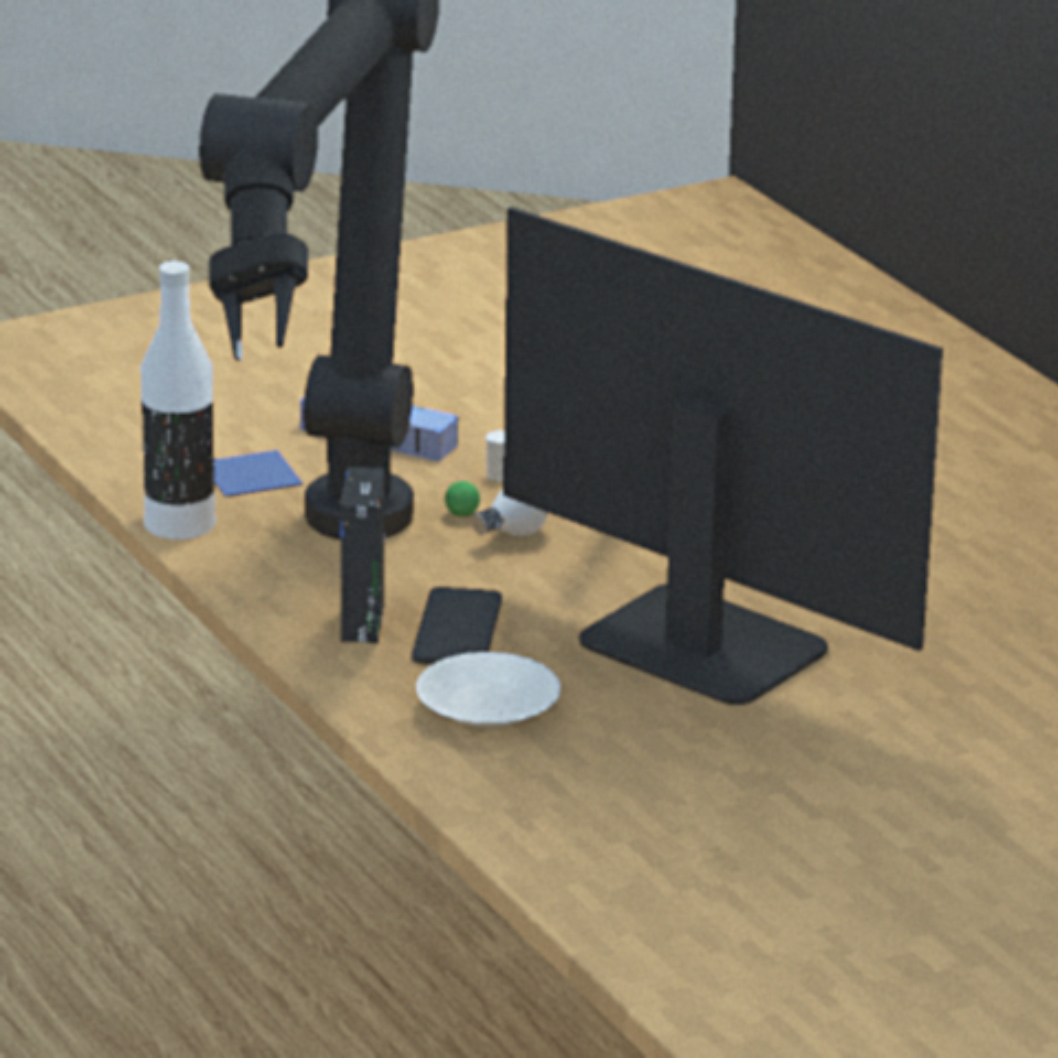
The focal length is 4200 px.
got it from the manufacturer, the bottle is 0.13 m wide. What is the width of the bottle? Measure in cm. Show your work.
Real span = 13.0 cm (as stated)
No estimate is needed, so the answer is 13.0 cm.
